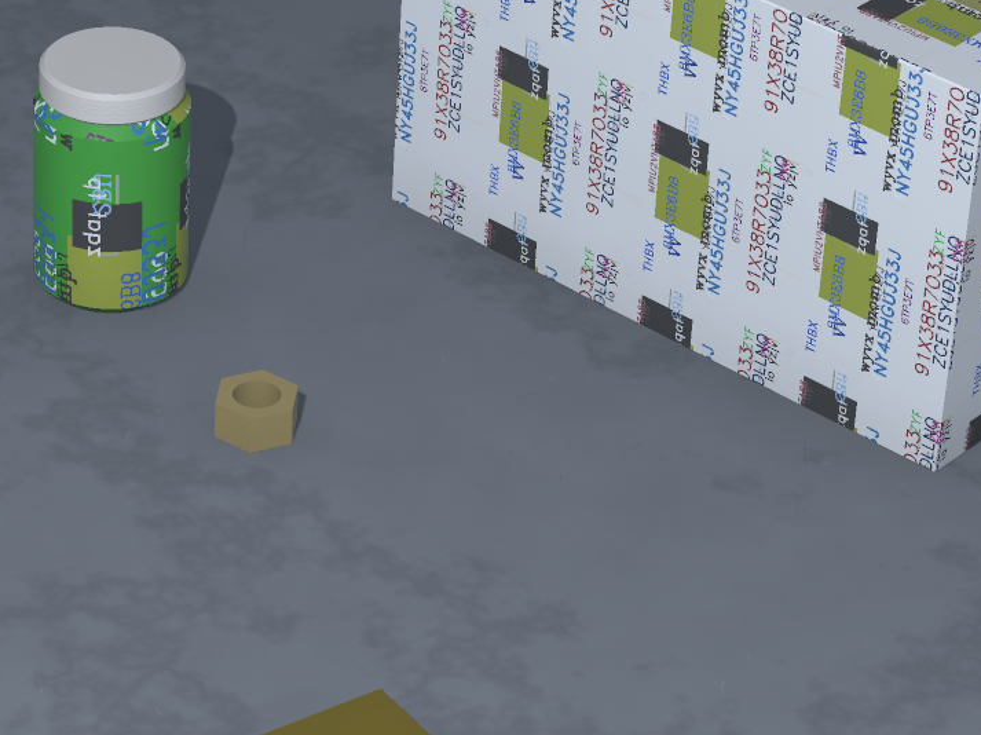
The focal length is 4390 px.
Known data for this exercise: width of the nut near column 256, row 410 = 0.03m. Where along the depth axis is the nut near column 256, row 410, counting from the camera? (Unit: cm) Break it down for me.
Actual span ≈ 3.0 cm (your figure)
Edges: (215, 411), (296, 411)
Span in the image = 296 - 215 = 81 px
Distance from the camera = focal length · actual span / span in the image = 4390 · 3.0 / 81 = 162.6 cm
